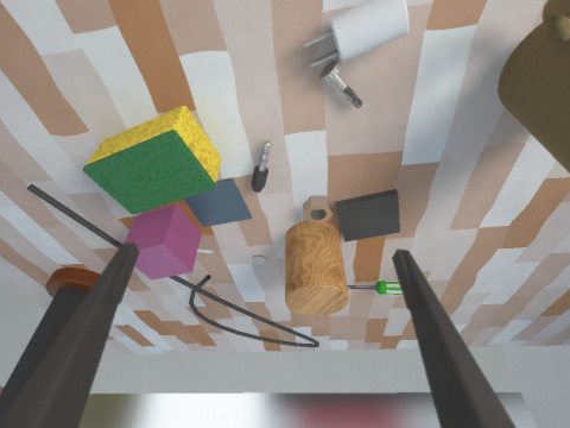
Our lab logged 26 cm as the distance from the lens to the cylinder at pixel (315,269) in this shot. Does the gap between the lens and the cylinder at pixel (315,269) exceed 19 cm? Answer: yes
